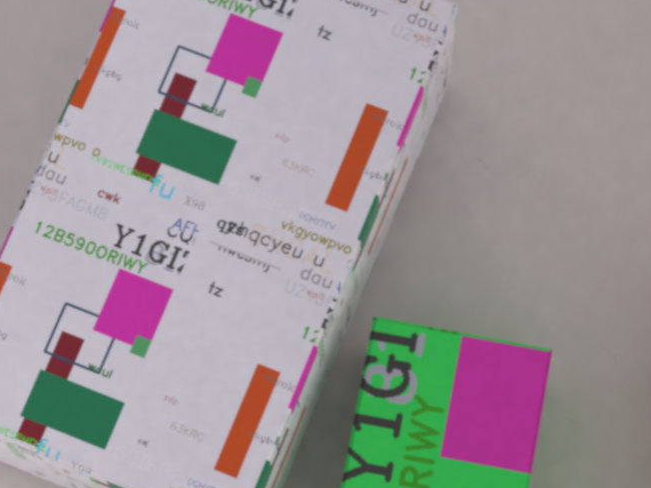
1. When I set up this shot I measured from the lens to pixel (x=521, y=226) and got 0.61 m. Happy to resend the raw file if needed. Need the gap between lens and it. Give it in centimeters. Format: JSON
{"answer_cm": 61}
